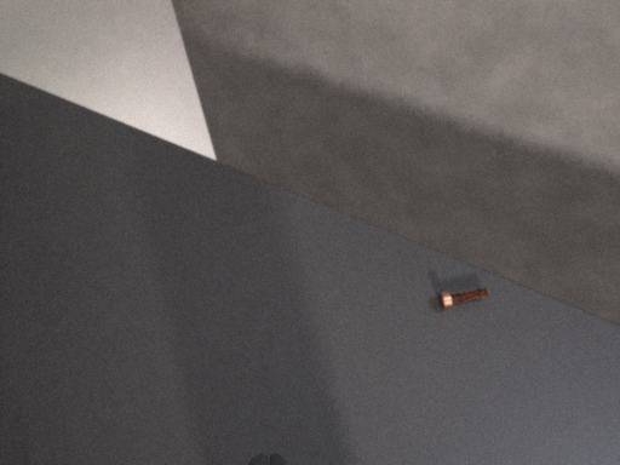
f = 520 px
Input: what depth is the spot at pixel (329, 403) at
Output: 25 centimetres
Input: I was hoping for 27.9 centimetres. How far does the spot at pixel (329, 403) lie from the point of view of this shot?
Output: 25 centimetres
